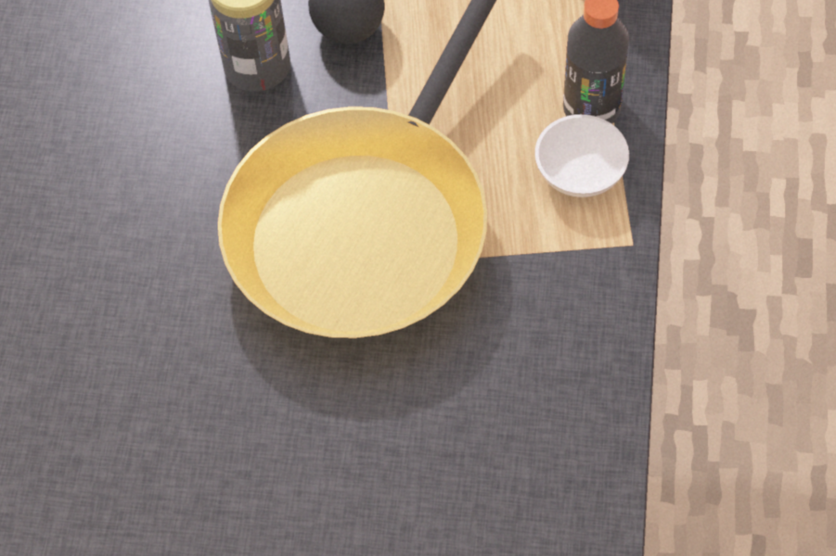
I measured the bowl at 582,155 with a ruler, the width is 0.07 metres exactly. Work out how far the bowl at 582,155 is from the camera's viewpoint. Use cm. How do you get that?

Actual size = 7.0 cm (your figure)
Opposite edges: (535, 156), (628, 156)
Size in pixels = 628 - 535 = 93 px
Focal length: about 1740 px
Distance from the camera = focal length * actual size / size in pixels = 1740 * 7.0 / 93 = 131.0 cm
